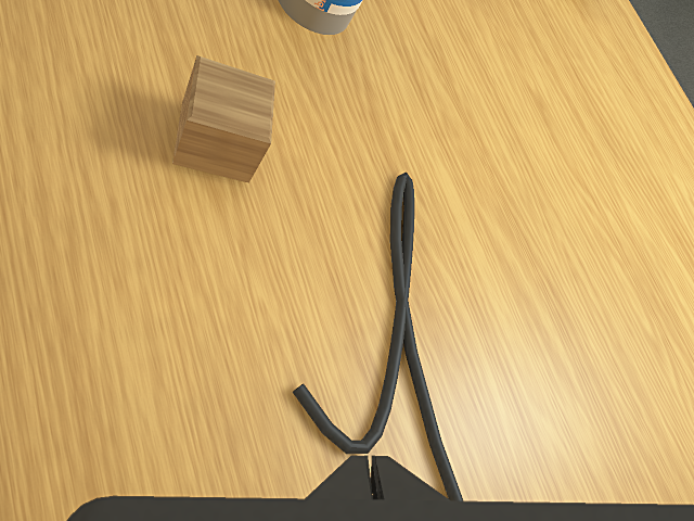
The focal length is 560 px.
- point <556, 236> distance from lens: 33 cm
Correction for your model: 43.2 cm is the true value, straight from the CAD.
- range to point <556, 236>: 43.2 cm
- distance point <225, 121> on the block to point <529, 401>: 24.8 cm
